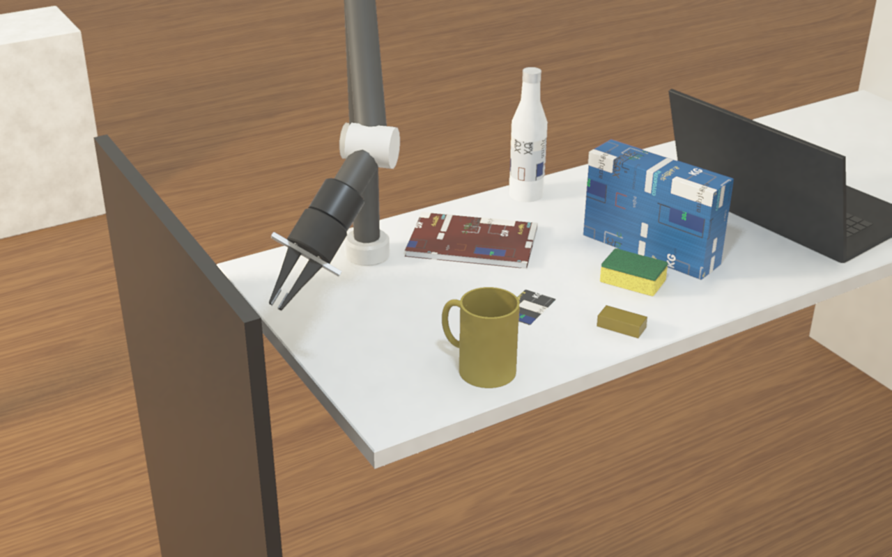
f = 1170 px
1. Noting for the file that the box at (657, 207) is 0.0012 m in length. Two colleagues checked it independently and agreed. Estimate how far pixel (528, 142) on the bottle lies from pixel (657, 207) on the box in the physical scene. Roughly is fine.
0.3 m.
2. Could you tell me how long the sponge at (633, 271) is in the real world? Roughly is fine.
0.1 m.
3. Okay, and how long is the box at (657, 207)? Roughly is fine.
I think there's been a mix-up: it looks like 0.2 m, not 0.0012 m.
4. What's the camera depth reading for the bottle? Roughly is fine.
2 m.
